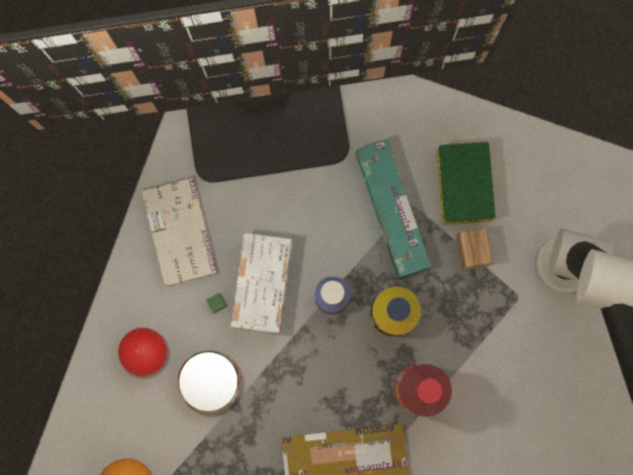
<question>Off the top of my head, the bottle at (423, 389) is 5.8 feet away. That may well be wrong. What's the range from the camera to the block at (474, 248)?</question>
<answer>5 feet</answer>
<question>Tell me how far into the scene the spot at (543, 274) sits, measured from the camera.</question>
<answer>5 feet</answer>
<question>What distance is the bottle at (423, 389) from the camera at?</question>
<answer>4.5 feet</answer>
